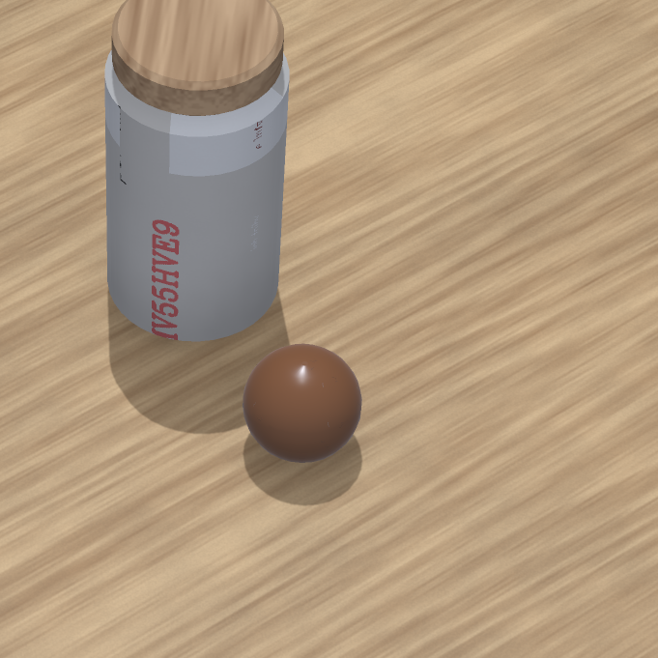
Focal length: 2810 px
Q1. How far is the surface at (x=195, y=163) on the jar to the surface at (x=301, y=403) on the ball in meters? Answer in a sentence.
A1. It comes to 0.086 meters.

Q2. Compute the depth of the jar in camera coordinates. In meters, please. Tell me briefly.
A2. About 0.91 meters.

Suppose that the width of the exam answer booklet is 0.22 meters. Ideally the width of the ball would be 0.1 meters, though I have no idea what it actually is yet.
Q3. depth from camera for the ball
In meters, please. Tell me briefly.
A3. Close to 0.918 meters.

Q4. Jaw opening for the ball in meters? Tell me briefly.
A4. 0.039 meters wide.

